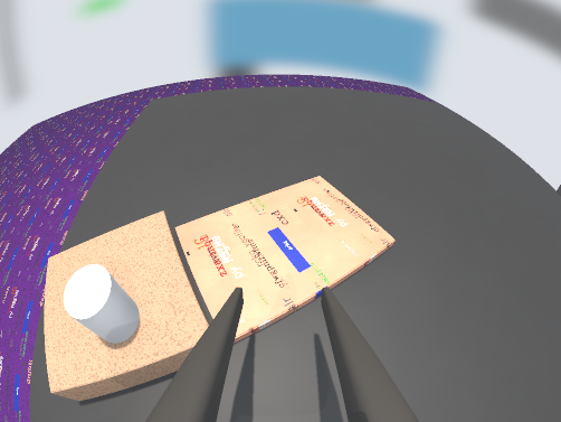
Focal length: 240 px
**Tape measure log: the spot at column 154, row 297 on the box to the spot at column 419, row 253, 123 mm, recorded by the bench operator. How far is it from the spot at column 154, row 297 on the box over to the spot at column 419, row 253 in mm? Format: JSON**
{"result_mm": 123}

